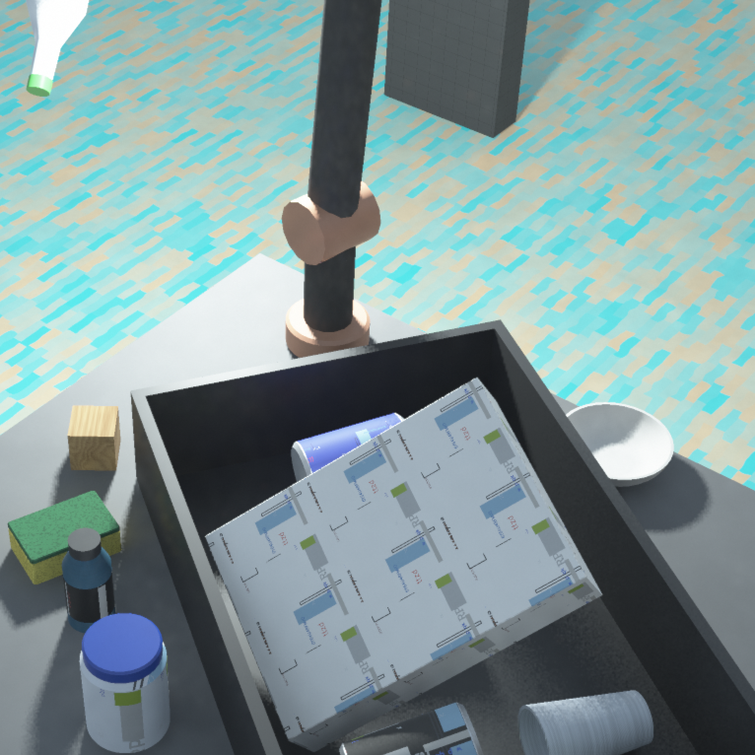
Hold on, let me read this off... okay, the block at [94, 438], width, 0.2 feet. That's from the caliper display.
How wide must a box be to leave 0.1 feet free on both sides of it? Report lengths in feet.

0.4 feet

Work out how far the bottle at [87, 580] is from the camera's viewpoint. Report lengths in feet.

5.5 feet

